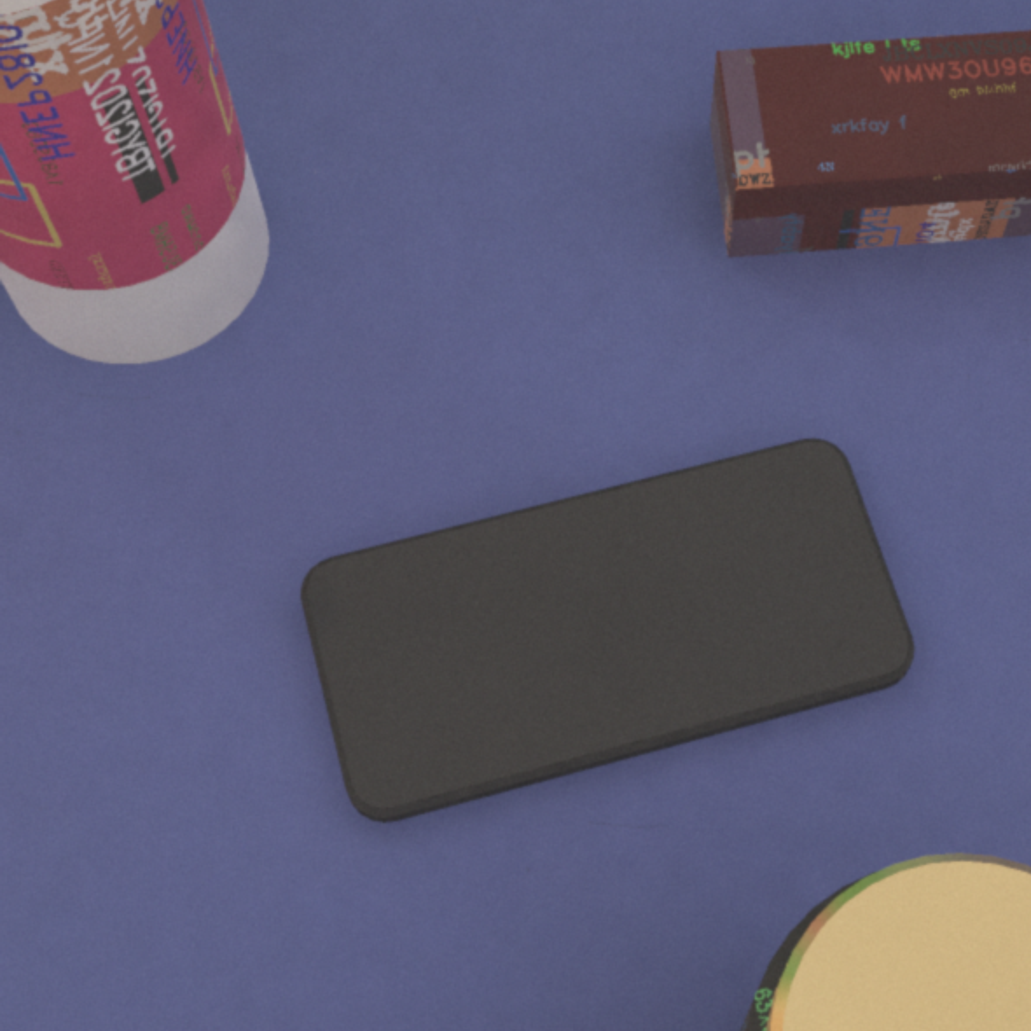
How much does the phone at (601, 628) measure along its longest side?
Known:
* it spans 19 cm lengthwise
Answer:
19 cm end to end.
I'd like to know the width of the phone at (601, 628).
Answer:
9.2 cm
